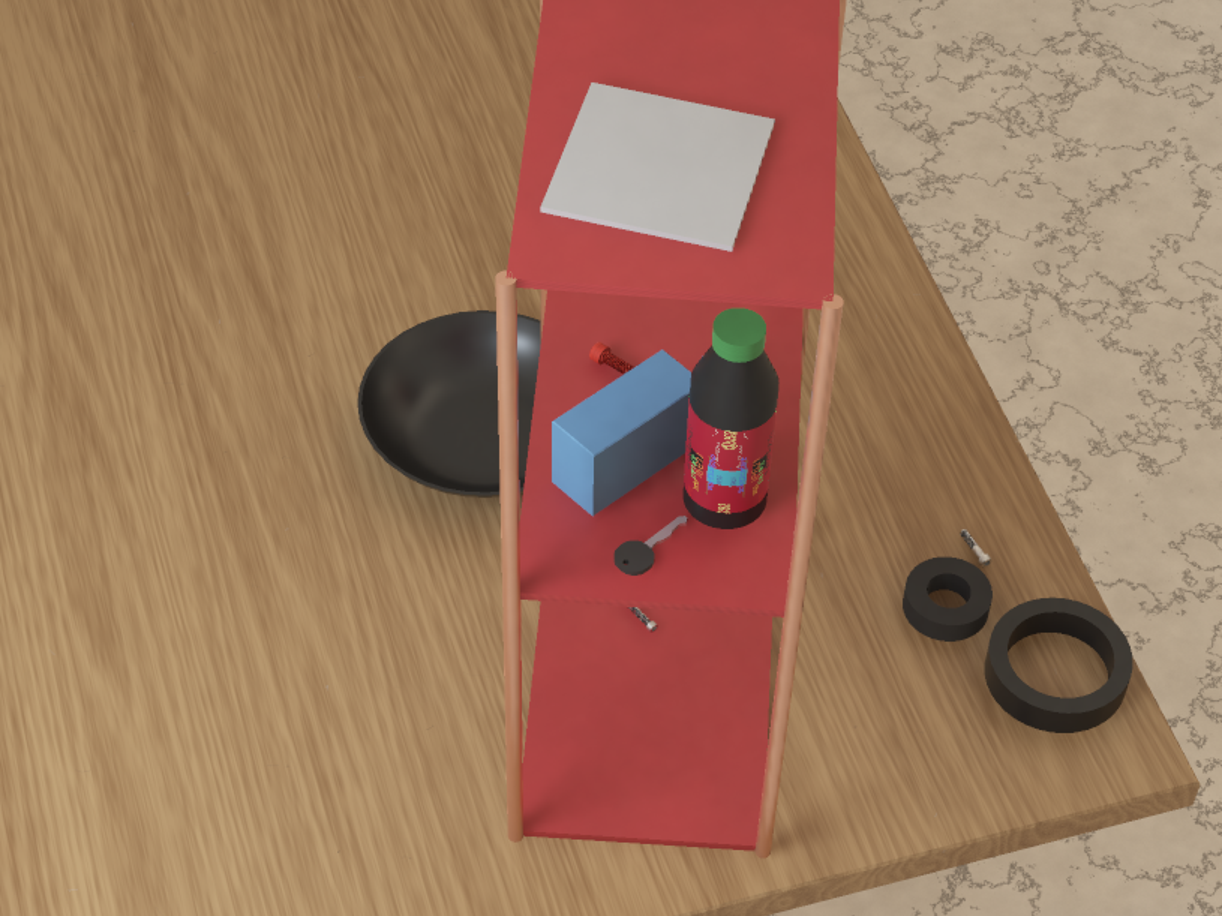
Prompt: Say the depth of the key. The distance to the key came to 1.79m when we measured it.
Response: 1.79m

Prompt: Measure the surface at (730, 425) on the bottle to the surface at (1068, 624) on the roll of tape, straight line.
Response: 0.54m

